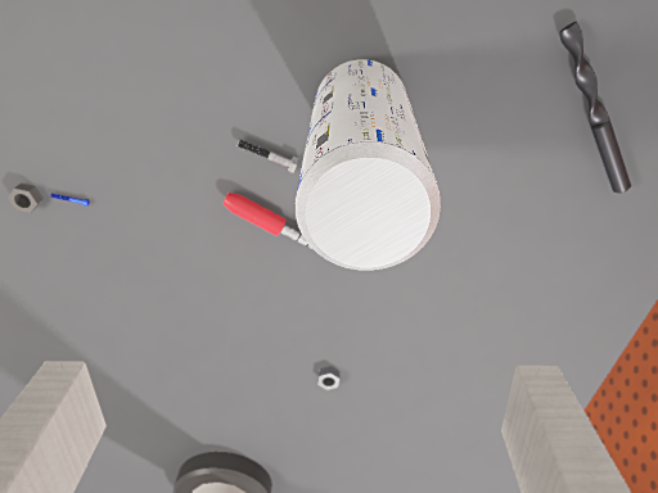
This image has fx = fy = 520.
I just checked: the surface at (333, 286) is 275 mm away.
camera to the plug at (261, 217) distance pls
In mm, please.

244

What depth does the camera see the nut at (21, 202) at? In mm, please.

251

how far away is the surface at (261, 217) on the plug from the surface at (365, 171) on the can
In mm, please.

120

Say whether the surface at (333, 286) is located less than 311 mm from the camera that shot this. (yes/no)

yes

